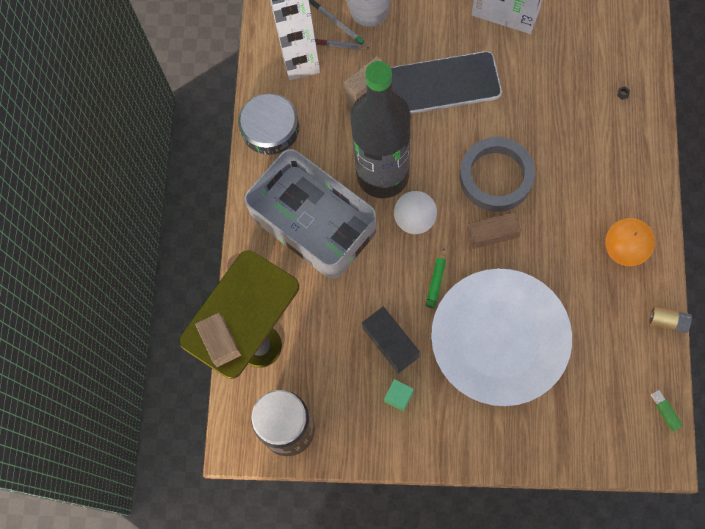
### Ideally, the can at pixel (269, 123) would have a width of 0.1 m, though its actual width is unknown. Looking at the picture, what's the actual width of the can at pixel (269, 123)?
0.08 m

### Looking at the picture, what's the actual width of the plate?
0.19 m

